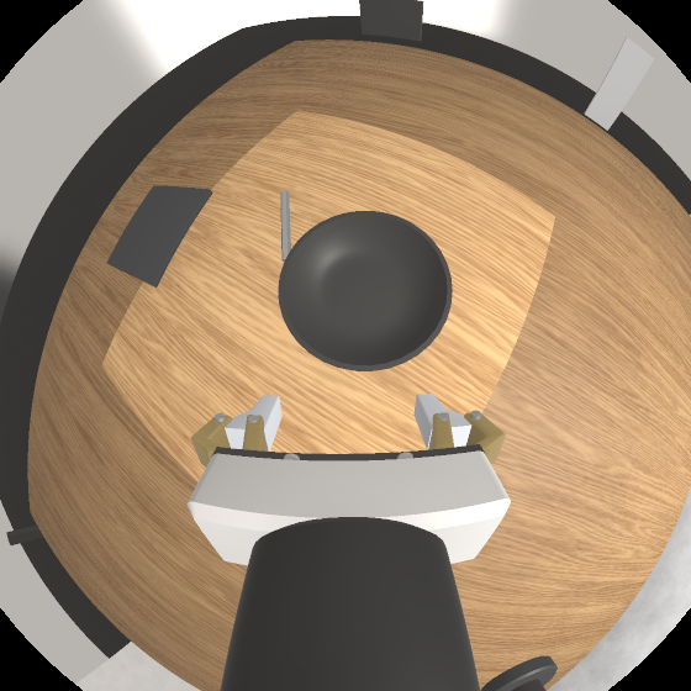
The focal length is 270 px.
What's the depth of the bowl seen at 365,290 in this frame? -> 163mm
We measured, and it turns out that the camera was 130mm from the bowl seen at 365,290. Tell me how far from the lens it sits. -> 130mm
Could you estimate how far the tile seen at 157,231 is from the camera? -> 153mm
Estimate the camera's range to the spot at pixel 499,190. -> 138mm
